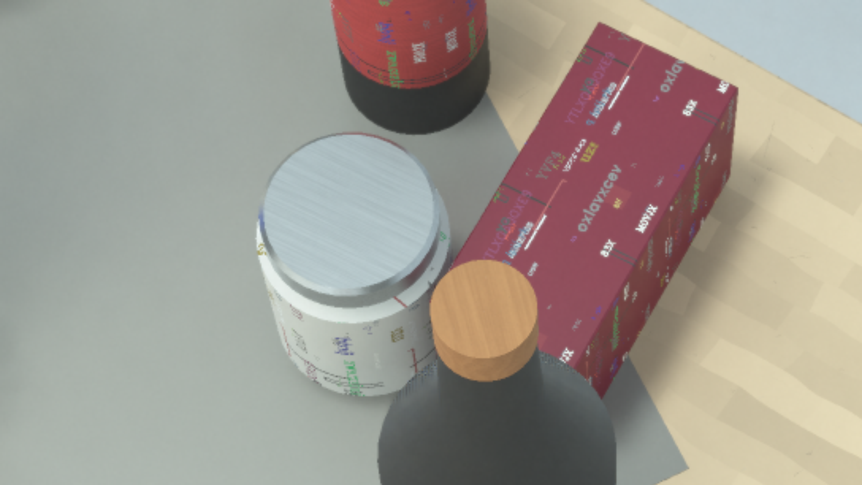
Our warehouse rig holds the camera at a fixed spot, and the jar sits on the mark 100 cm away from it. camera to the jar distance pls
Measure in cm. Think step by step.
Depth ≈ 100.0 cm, as given
There's nothing to calculate: the depth is 100.0 cm.
